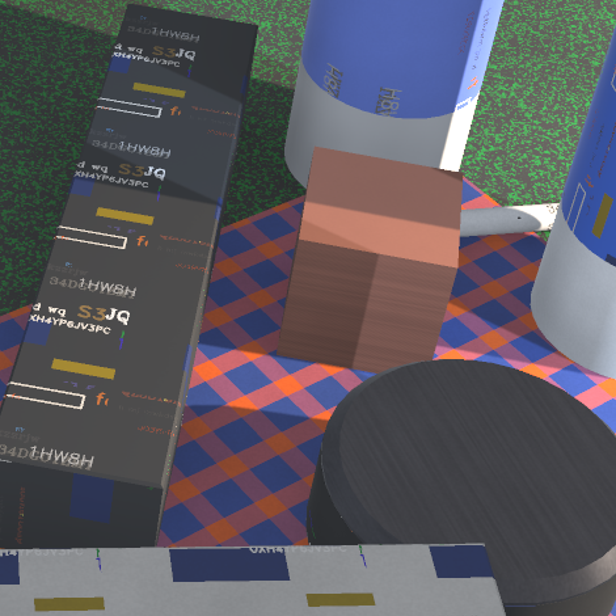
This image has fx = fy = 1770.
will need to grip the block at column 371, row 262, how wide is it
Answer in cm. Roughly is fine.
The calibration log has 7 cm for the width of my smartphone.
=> My estimate is 5 cm.
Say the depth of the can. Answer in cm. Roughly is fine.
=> Maybe 45 cm.
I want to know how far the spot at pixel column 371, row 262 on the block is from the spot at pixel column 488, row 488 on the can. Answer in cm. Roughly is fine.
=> 8 cm or so.
